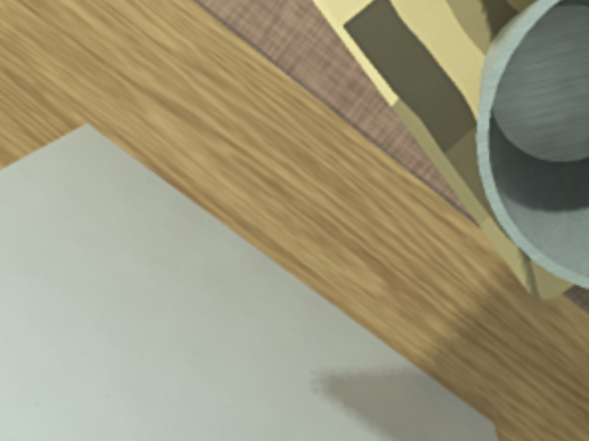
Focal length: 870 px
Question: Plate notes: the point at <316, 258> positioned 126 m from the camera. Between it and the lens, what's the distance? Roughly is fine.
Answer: It looks closer to 126 cm, so I'd double-check that 126 m.

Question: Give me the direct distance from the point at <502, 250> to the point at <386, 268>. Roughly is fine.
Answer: Around 91 cm.

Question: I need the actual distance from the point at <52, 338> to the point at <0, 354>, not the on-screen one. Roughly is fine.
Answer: Roughly 7 cm in a straight line.

